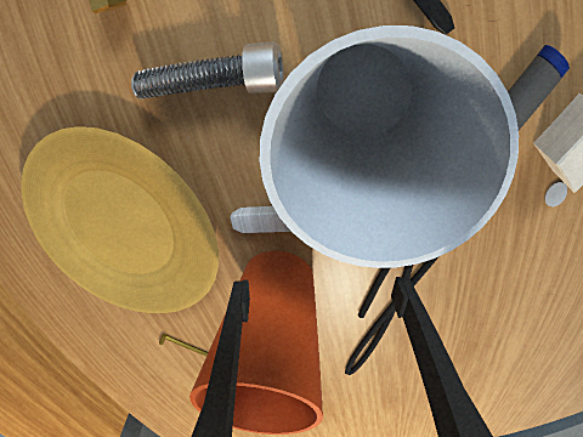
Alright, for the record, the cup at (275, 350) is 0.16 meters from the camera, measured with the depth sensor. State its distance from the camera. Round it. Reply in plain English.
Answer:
Seen from the camera, the cup at (275, 350) lies at a depth of 0.16 meters.
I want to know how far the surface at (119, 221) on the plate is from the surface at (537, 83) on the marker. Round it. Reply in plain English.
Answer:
Measured point to point, the surface at (119, 221) on the plate and the surface at (537, 83) on the marker are 0.27 meters apart.
